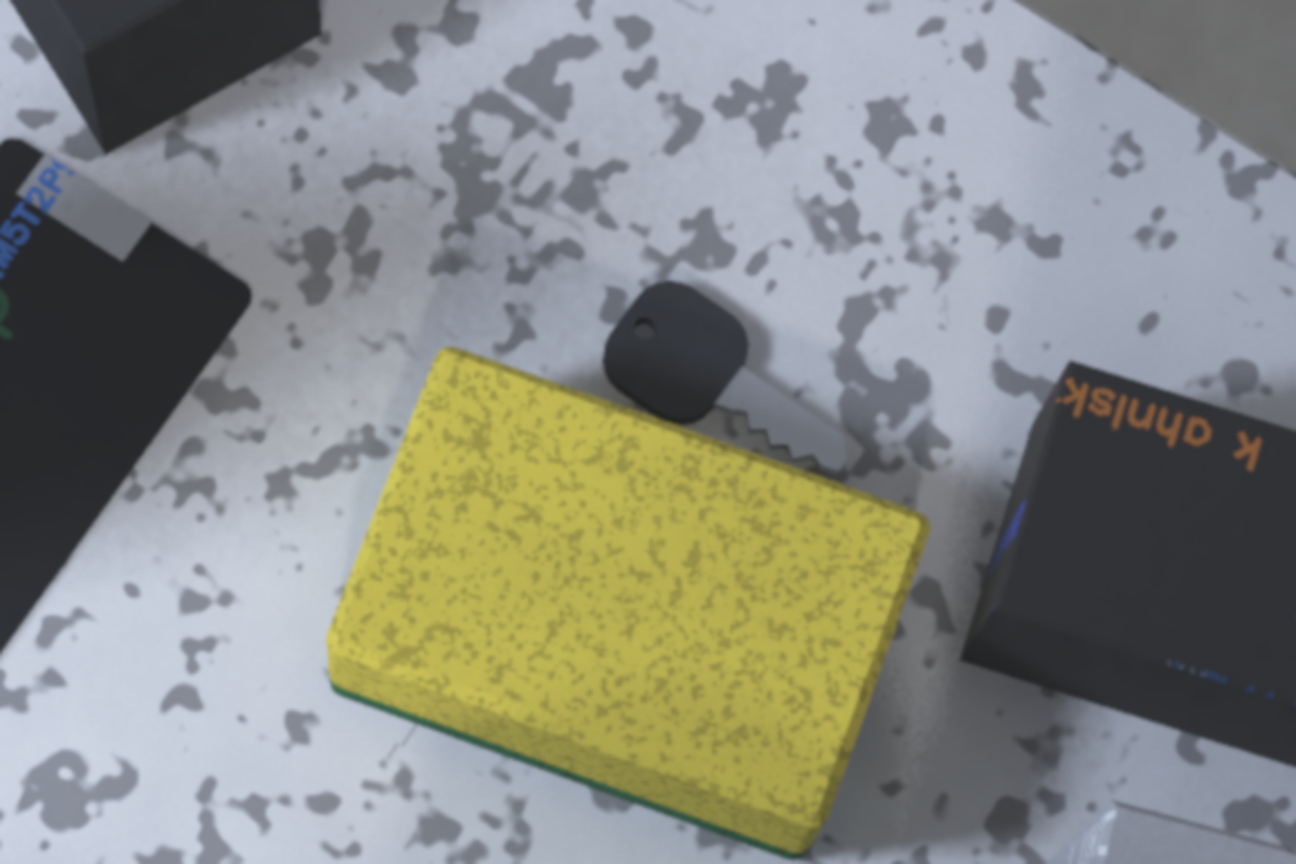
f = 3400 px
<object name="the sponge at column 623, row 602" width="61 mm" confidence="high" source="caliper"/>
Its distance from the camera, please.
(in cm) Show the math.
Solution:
True size = 6.1 cm (given)
Edges: (559, 775), (683, 429)
Size in the image = sqrt((683 - 559)^2 + (775 - 429)^2) = 368 px
Distance = focal length * true size / size in the image = 3400 * 6.1 / 368 = 56.4 cm
